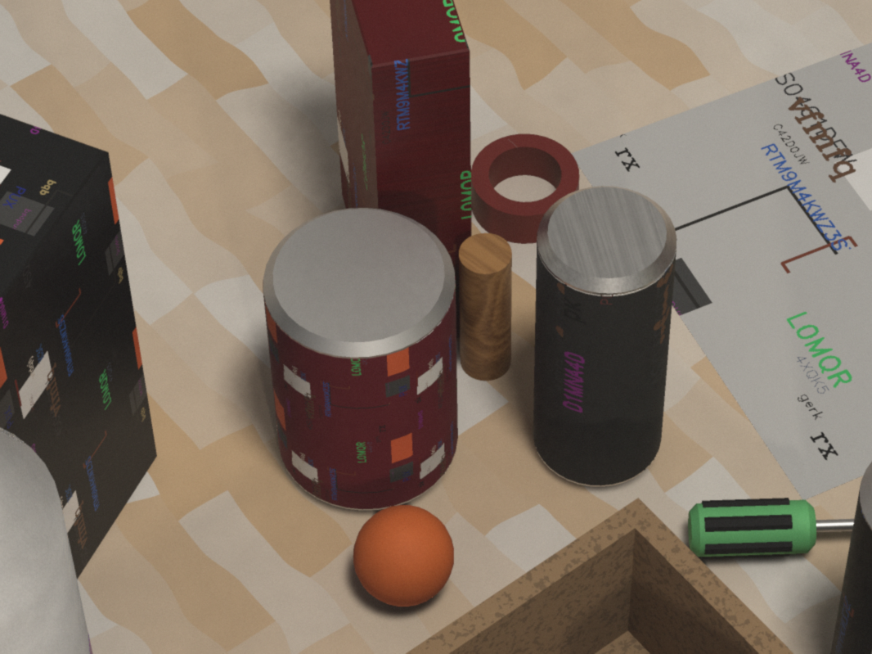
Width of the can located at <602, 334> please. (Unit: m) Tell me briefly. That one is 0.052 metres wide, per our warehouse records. 0.052 metres wide.
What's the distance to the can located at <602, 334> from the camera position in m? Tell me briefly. It's 1.087 metres away.
